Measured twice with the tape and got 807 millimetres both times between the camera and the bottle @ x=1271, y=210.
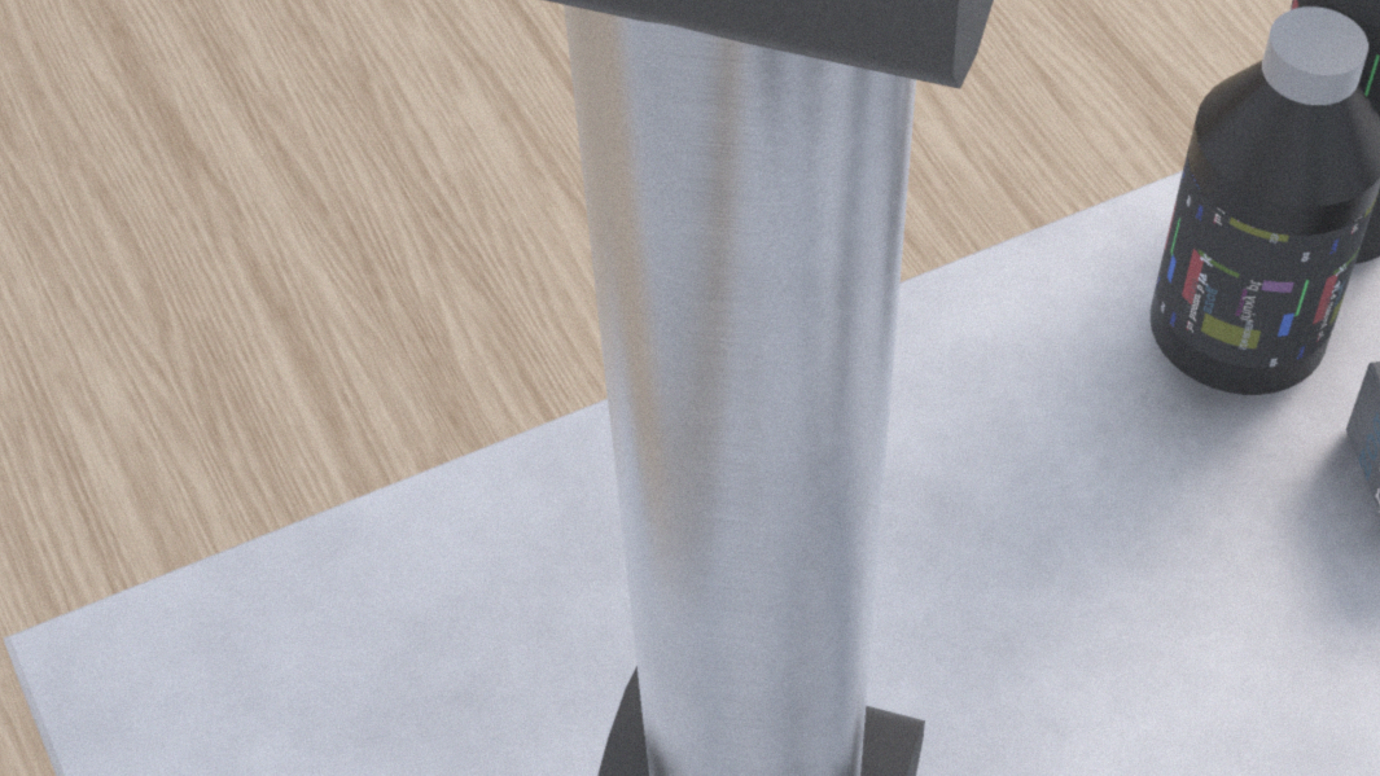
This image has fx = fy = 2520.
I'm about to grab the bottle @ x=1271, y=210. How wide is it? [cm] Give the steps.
Distance = 80.7 cm (from the question)
Endpoints: (1184, 171), (1365, 228)
Size in pixels = sqrt((1365 - 1184)^2 + (228 - 171)^2) = 190 px
Physical size = distance * size in pixels / focal length = 80.7 * 190 / 2520 = 6.1 cm
